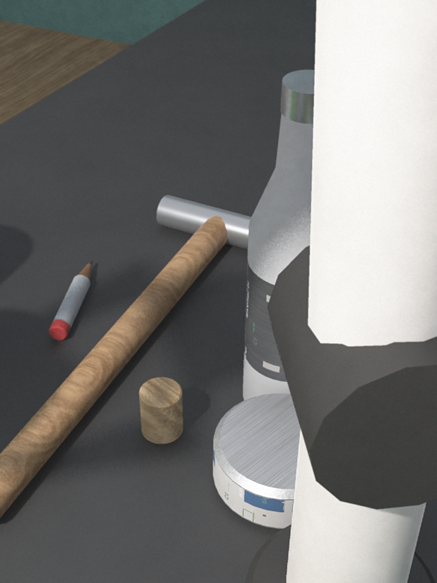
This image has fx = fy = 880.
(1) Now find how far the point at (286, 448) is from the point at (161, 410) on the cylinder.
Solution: Approximately 8.3 cm.
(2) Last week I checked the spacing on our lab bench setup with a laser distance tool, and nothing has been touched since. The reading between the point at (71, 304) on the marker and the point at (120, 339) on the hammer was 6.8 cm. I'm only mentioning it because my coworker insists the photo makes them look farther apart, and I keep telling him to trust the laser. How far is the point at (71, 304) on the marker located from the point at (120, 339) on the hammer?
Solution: 6.8 cm.
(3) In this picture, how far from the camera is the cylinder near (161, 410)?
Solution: Approximately 54.7 cm.
